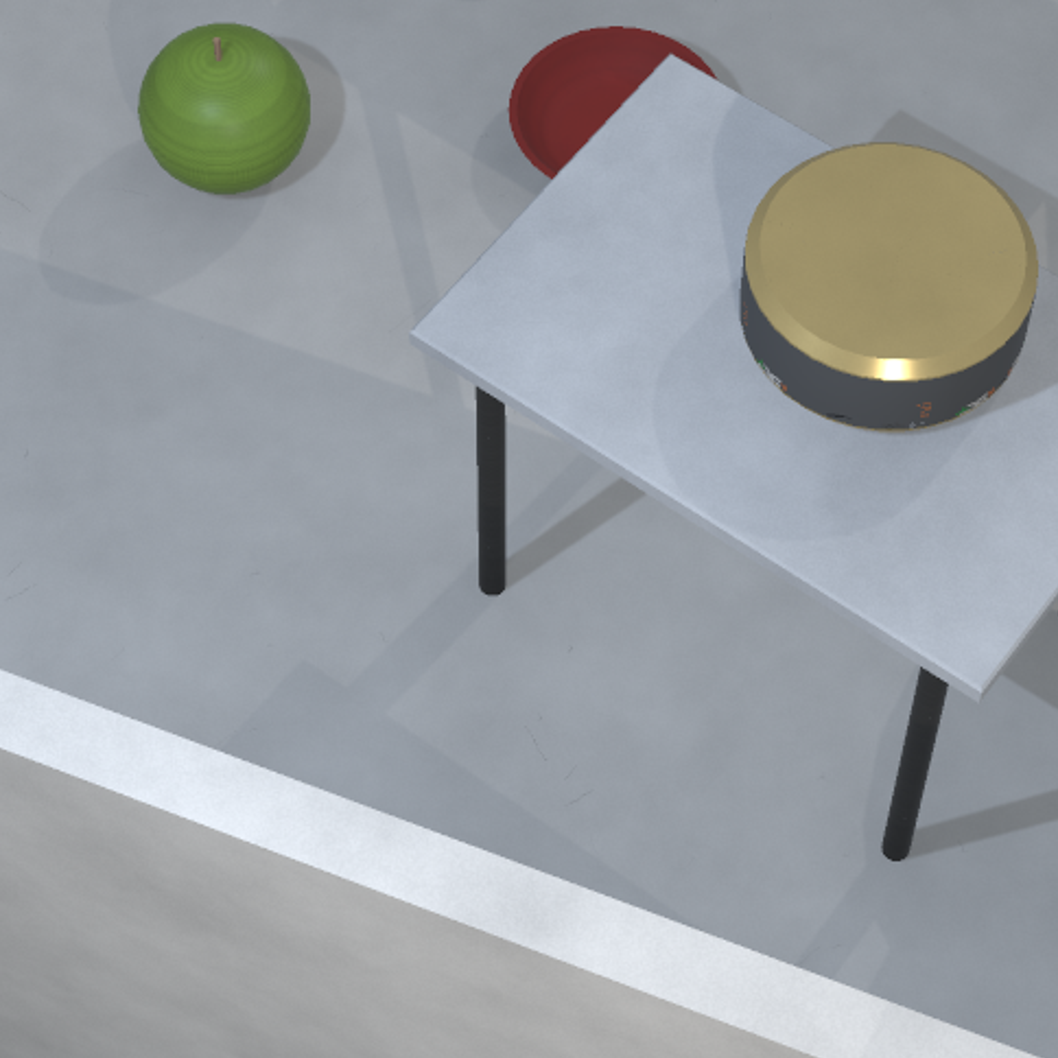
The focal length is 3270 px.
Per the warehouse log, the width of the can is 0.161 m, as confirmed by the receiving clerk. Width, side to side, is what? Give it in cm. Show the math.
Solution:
Actual span ≈ 16.1 cm (your figure)
So the width is 16.1 cm.
